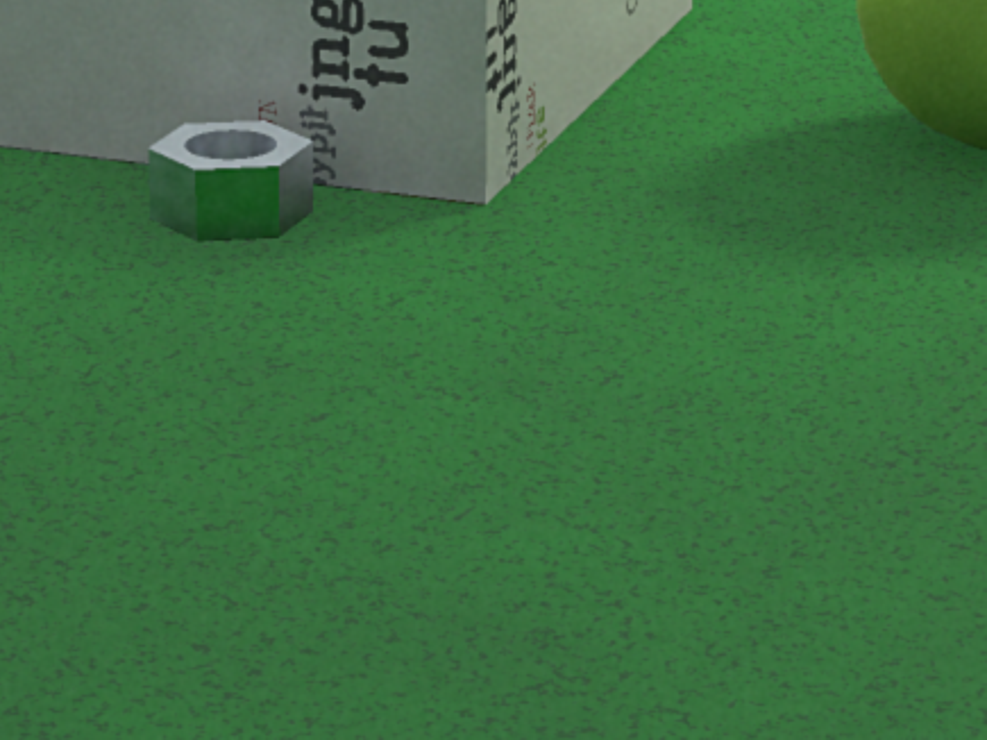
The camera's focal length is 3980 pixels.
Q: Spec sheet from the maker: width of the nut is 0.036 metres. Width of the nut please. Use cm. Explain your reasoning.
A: Physical size ≈ 3.6 cm (from the question)
So the width is 3.6 cm.
